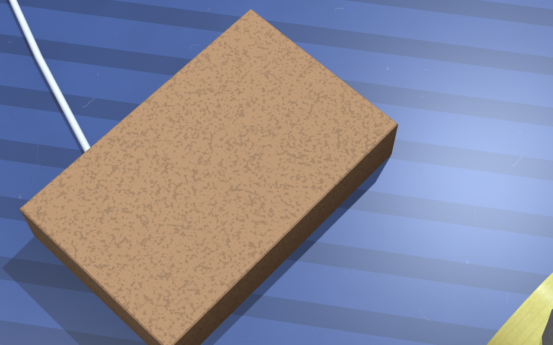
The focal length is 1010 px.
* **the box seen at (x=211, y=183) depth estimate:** 49.3 cm
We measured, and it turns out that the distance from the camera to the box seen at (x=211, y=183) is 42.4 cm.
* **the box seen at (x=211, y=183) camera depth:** 42.4 cm
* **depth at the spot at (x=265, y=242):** 41.2 cm
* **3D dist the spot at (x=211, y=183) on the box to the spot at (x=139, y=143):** 3.6 cm
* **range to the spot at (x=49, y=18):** 49.7 cm
